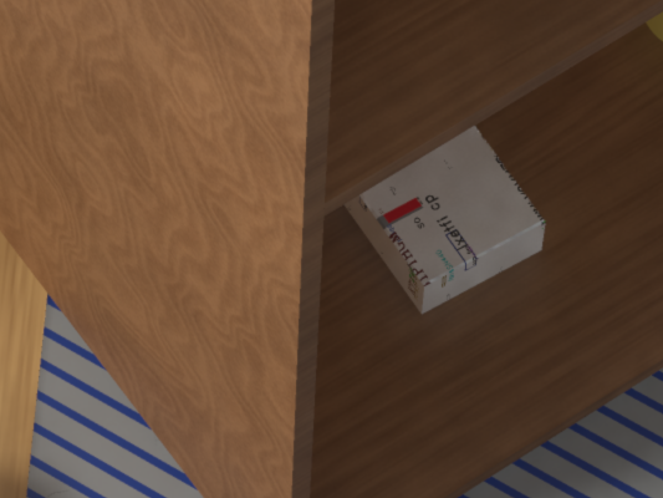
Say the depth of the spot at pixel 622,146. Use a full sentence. The spot at pixel 622,146 is at a depth of 146.1 cm.
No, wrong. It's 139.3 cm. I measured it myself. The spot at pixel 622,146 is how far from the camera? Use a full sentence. The spot at pixel 622,146 has a depth from the camera of 139.3 cm.
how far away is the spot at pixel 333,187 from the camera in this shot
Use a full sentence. Seen from the camera, the spot at pixel 333,187 lies at a depth of 109.5 cm.
